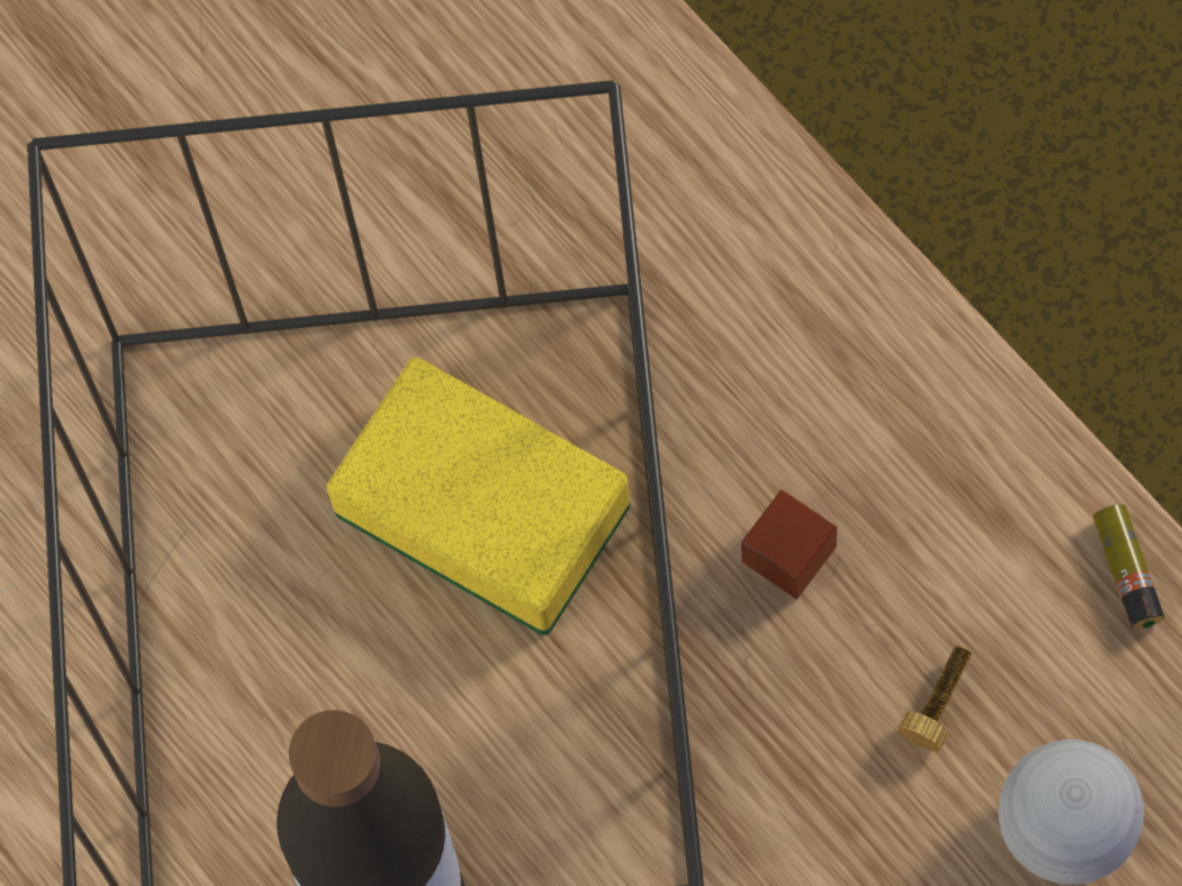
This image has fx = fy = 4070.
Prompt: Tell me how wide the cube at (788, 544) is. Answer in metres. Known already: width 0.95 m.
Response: I think there's been a mix-up: it looks like 0.03 m, not 0.95 m.

